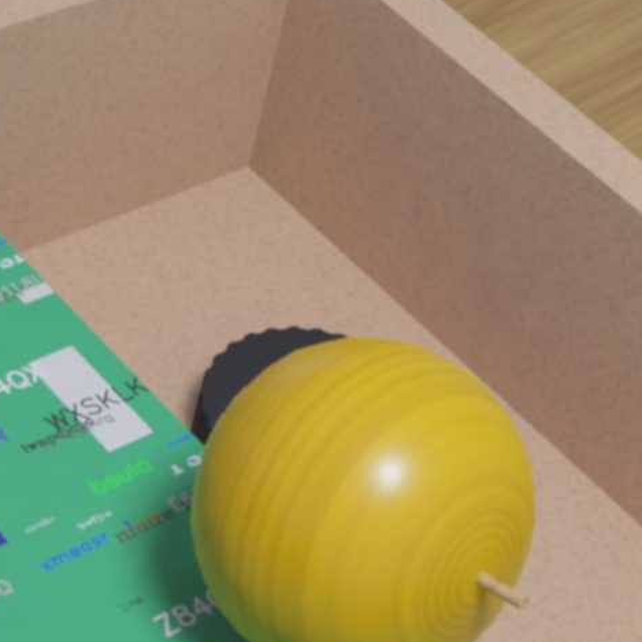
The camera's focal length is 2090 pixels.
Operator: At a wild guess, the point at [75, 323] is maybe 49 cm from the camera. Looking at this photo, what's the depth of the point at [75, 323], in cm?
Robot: Close to 45 centimetres.
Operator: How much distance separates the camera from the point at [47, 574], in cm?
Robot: Somewhere near 39.8 centimetres.
